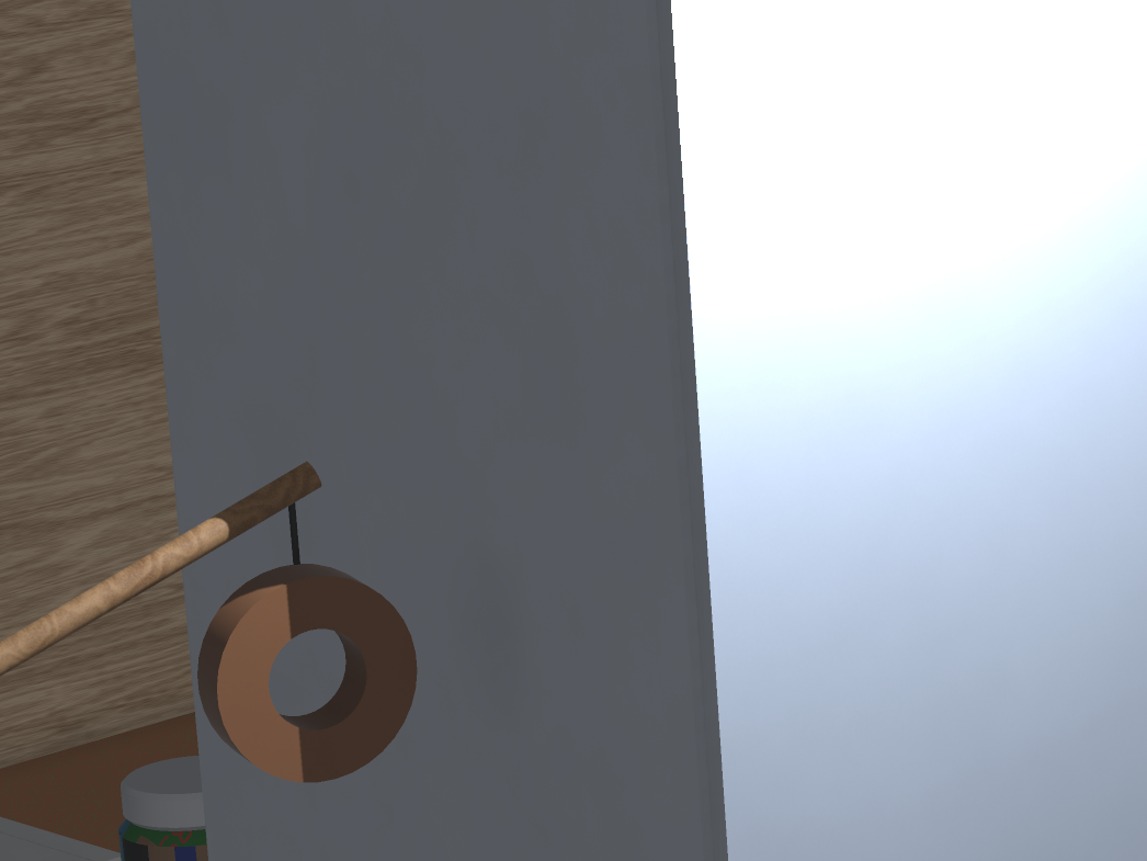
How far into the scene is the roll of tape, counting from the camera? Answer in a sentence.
The z-distance from the camera to the roll of tape is 5.1 feet.
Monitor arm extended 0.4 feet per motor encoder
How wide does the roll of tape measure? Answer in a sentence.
Measured across, the roll of tape comes to 0.2 feet.
